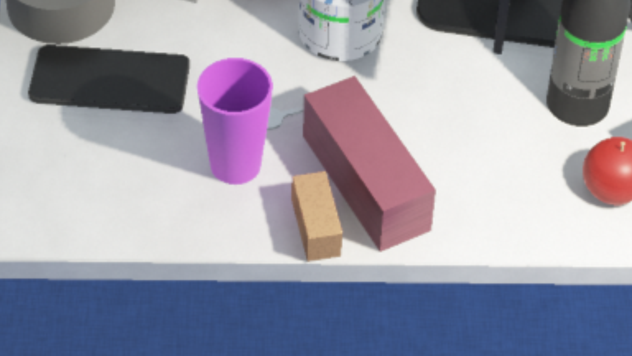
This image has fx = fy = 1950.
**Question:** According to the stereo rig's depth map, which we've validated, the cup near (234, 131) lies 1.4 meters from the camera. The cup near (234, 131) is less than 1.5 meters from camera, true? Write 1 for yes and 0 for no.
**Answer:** 1

